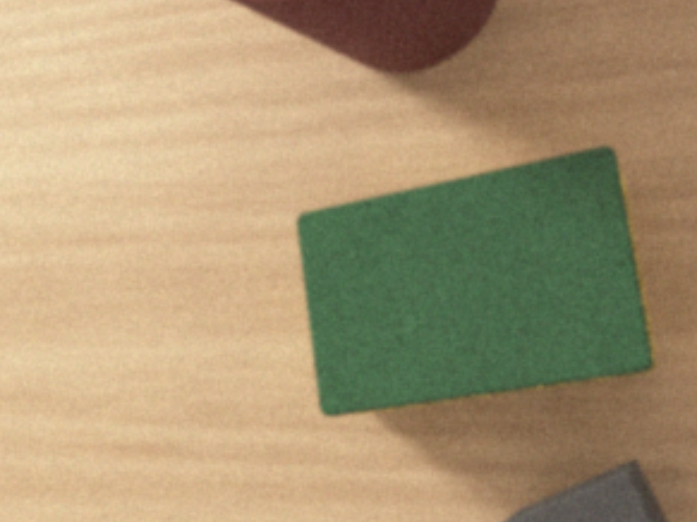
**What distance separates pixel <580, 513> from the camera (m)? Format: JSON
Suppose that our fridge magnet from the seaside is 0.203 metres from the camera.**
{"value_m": 0.21}

